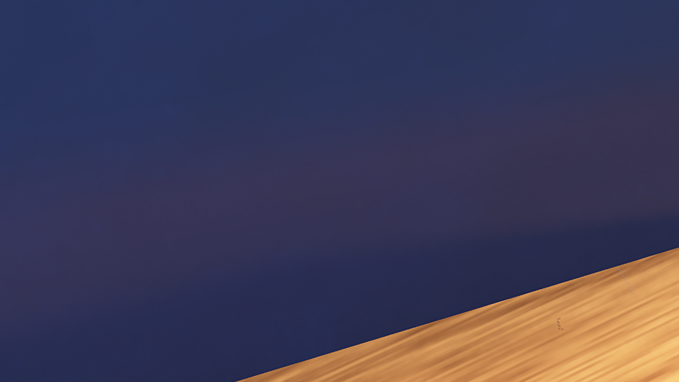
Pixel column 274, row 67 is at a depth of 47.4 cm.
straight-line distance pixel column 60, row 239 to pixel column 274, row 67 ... 6.6 cm
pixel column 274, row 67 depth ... 47.4 cm
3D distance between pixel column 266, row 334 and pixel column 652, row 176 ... 11.6 cm
